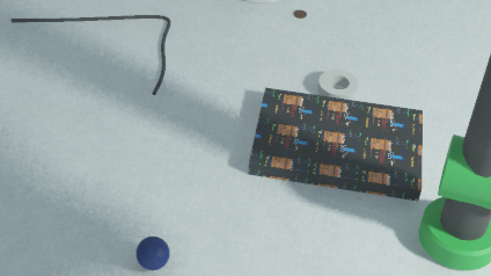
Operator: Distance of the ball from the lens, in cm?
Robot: 101.4
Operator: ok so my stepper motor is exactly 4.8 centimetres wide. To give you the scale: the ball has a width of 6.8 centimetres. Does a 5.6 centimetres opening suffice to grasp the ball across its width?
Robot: No
